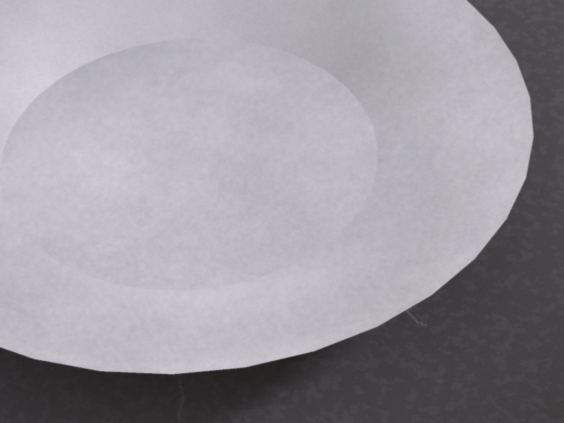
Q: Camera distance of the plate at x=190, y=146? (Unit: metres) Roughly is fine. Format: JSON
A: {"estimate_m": 0.36}
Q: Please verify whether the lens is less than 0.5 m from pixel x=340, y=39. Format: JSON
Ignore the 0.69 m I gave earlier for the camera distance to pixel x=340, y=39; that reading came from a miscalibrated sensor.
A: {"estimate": true}
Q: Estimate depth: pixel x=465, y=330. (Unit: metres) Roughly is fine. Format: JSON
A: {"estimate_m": 0.32}
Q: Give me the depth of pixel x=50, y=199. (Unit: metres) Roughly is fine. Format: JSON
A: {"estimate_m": 0.35}
